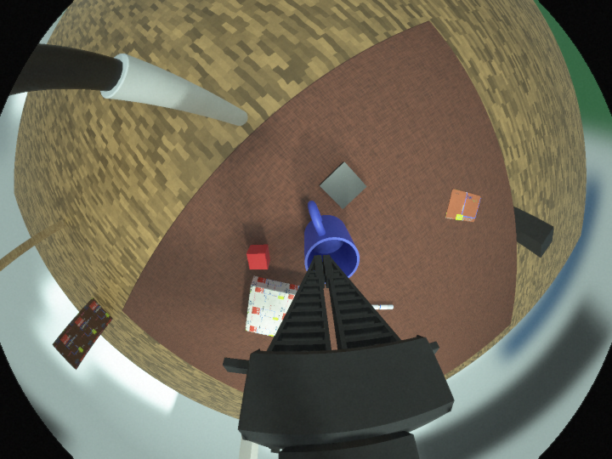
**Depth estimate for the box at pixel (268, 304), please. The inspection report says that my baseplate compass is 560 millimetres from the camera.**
331 millimetres

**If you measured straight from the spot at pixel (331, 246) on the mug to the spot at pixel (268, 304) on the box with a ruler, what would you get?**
148 millimetres

